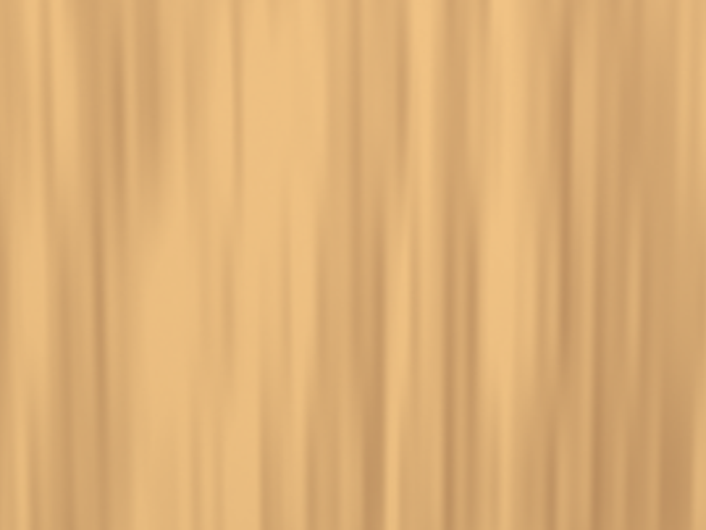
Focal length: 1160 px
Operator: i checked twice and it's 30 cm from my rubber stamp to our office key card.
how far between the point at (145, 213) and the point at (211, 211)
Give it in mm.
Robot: 8mm
